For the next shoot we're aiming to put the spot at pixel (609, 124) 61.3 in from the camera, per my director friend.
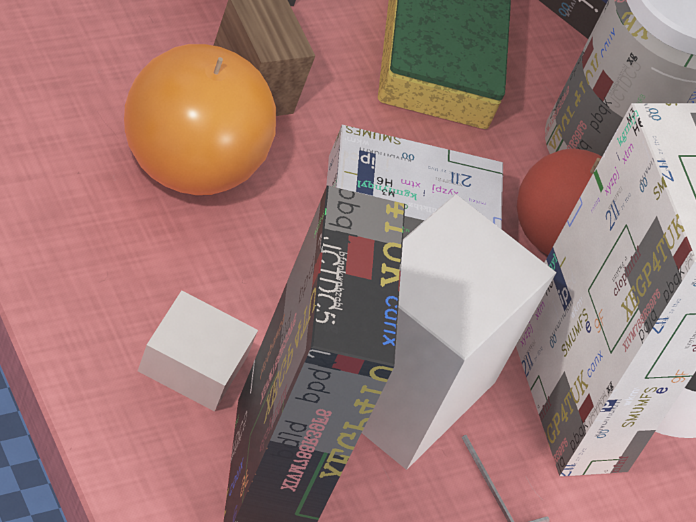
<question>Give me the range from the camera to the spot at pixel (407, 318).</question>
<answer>42 in</answer>
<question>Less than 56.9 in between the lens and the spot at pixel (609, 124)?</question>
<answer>Yes</answer>
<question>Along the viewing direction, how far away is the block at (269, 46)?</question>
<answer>47.8 in</answer>
